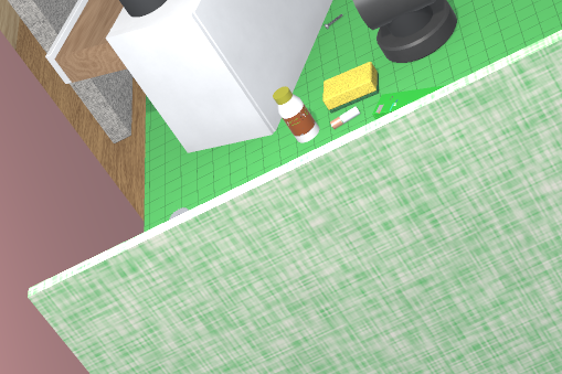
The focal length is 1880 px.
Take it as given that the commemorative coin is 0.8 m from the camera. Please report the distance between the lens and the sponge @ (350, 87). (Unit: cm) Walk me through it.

Real span ≈ 9.5 cm
Edges: (324, 98), (378, 75)
Span in pixels = √((378 - 324)² + (98 - 75)²) = 59 px
Distance from the camera = focal length · real span / span in pixels = 1880 · 9.5 / 59 = 302.7 cm
